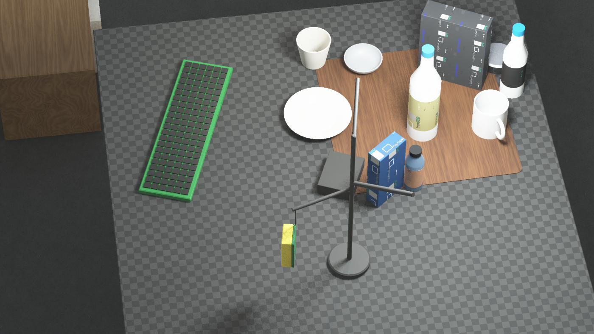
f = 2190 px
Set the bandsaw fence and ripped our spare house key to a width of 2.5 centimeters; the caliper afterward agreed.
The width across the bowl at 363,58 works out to 10 centimeters.
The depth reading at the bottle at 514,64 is 541 centimeters.
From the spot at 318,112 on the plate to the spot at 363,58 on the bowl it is 22 centimeters.
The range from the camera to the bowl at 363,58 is 558 centimeters.
